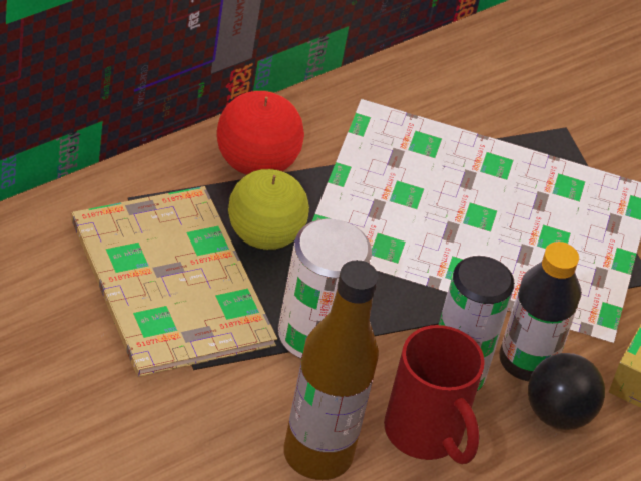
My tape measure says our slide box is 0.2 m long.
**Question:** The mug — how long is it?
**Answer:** 0.12 m

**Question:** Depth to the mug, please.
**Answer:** 1.86 m

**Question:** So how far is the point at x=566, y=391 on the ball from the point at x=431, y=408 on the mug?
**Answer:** 0.13 m

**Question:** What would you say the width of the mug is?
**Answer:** 0.07 m

